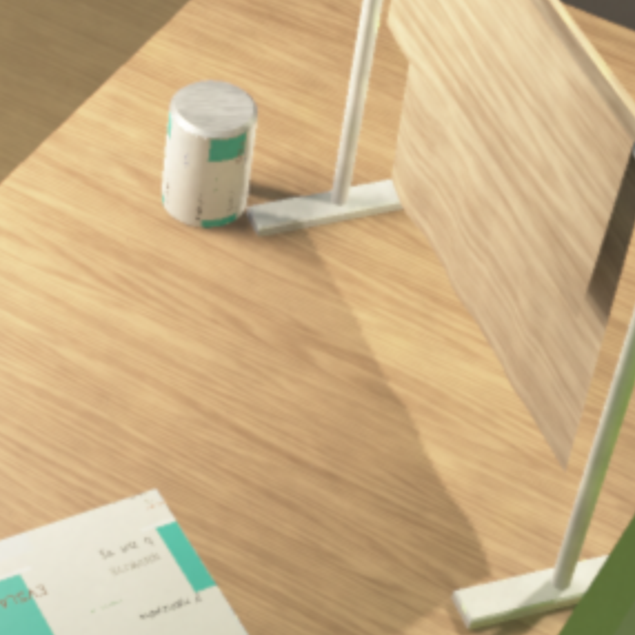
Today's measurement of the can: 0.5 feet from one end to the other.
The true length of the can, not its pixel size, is 0.5 feet.
